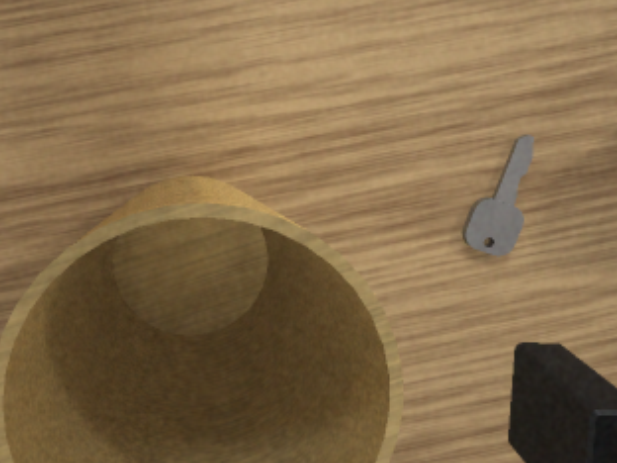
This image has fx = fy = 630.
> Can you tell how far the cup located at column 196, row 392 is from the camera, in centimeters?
21.1 centimetres
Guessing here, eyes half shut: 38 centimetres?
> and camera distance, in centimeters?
21.1 centimetres
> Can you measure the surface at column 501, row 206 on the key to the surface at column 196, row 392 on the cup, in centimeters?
13.1 centimetres
